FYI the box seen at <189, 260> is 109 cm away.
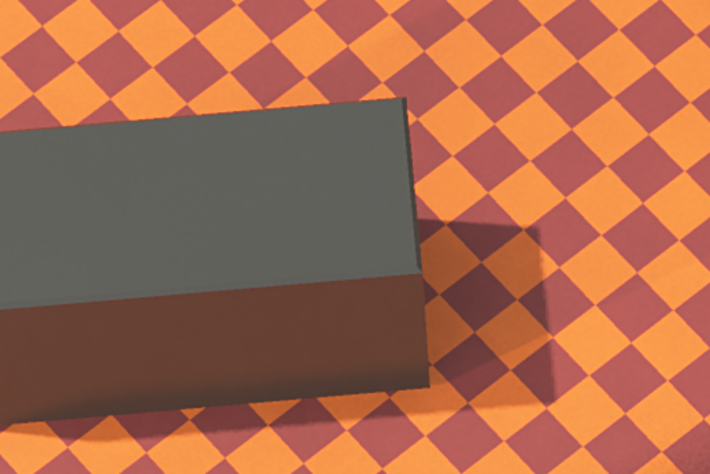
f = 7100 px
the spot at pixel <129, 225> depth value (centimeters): 109
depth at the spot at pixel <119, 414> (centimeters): 112
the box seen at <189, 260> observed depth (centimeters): 109
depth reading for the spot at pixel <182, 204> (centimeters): 109
